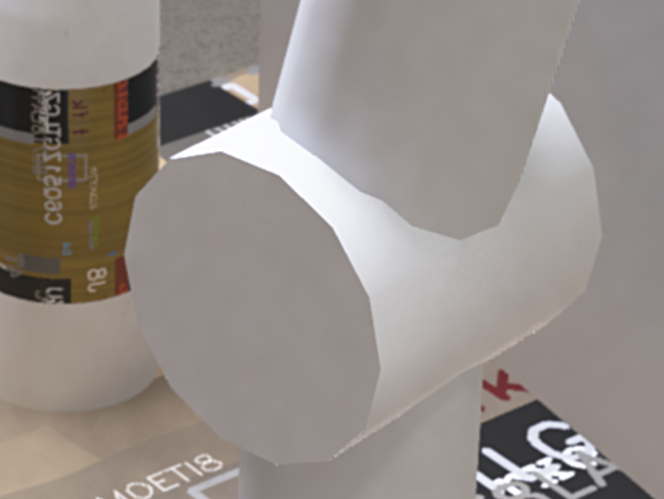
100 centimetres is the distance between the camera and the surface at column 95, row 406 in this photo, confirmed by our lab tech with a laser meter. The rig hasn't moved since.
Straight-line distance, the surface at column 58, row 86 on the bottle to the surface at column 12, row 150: 3 centimetres.
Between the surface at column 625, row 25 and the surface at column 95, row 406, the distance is 21 centimetres.
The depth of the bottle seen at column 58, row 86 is 94 centimetres.
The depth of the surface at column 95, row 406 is 100 centimetres.
